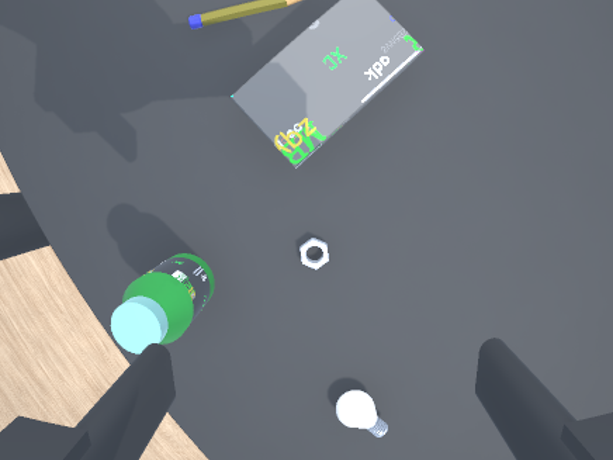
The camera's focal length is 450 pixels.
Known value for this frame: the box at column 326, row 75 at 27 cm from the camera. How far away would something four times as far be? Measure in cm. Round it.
That comes to 108 cm.

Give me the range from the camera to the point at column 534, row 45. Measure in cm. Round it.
Depth: 31 cm.

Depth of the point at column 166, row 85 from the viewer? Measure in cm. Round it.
That's 32 cm.

